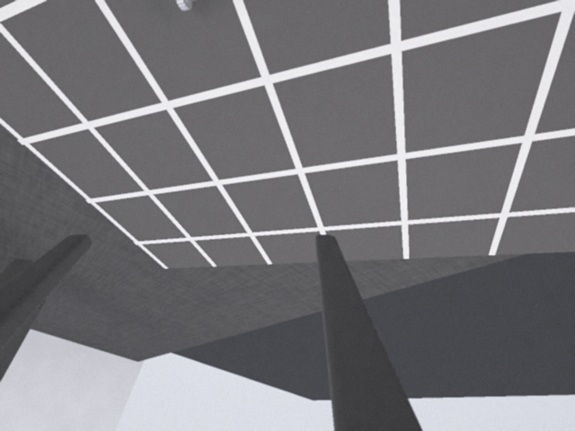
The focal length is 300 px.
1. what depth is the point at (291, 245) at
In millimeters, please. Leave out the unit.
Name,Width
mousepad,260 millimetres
232
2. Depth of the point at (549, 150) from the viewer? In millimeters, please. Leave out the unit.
141
